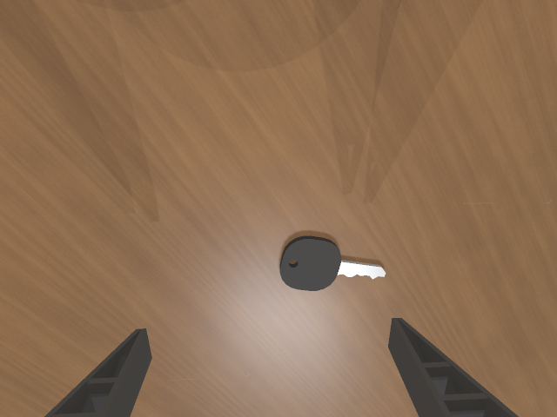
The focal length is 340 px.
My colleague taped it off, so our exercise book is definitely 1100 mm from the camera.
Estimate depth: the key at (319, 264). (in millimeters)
149 mm
